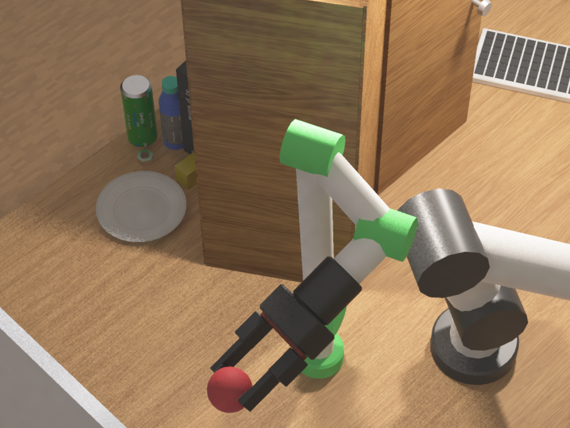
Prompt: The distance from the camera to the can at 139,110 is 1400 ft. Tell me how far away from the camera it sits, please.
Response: That 1400 ft doesn't fit this picture. I'd estimate 7.8 ft.

